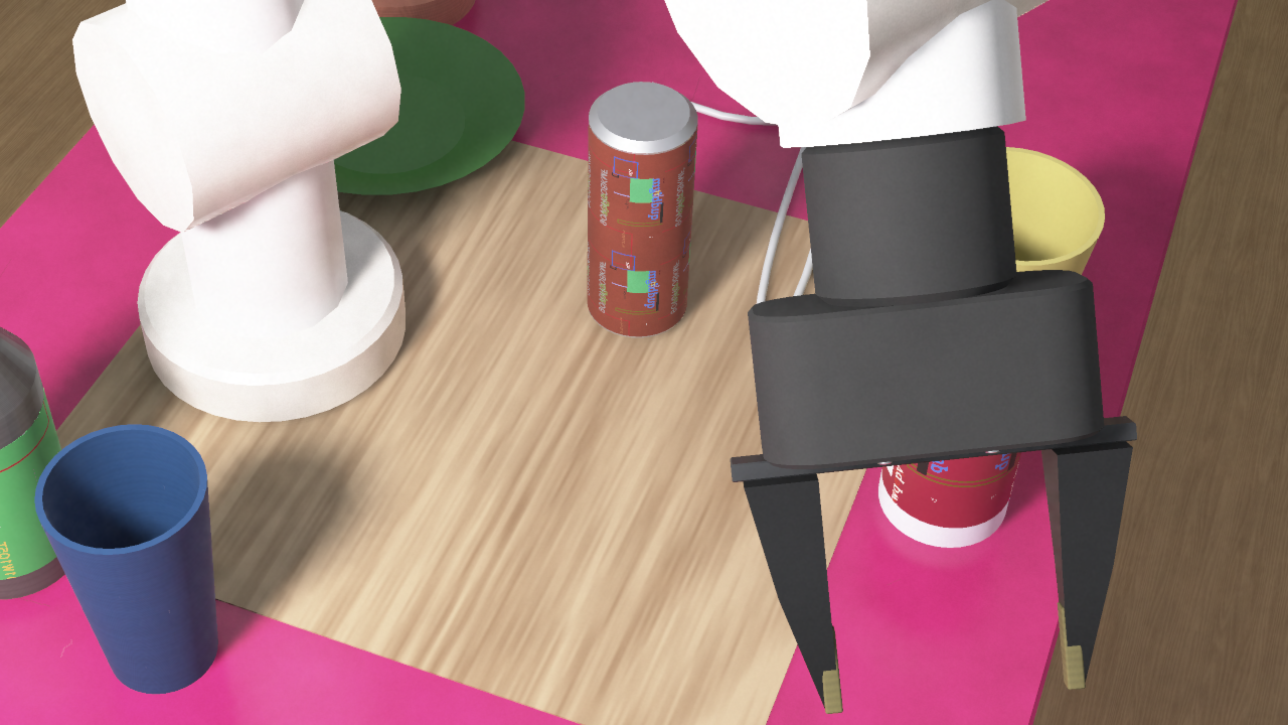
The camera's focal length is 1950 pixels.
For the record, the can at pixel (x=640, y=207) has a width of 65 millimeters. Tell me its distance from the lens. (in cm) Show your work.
Actual size = 6.5 cm (as stated)
Edge pixels: (588, 208), (691, 211)
Apparent size = sqrt((691 - 588)**2 + (211 - 208)**2) = 103 px
Depth = focal length * actual size / apparent size = 1950 * 6.5 / 103 = 123.1 cm
